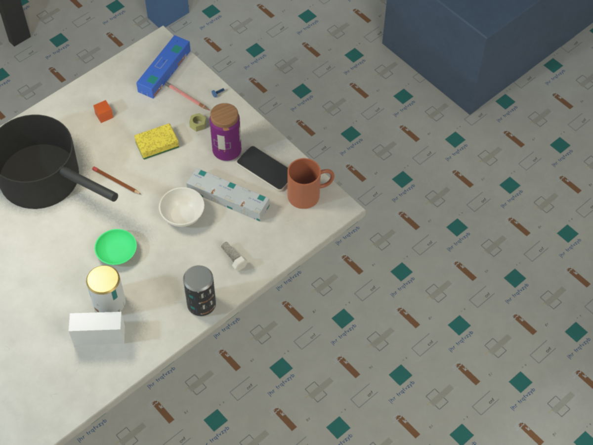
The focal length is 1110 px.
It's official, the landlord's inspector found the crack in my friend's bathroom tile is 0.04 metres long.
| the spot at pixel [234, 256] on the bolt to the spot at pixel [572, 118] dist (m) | 1.6 |
